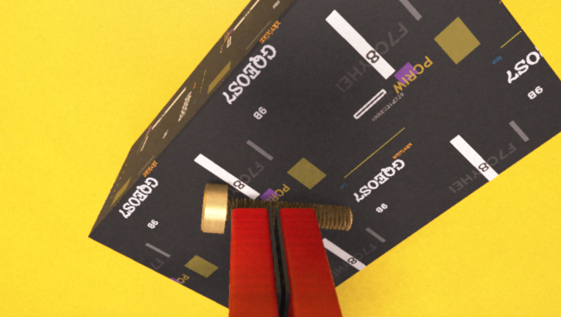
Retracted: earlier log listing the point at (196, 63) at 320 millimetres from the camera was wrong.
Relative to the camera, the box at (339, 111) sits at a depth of 110 millimetres.
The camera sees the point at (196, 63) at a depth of 163 millimetres.
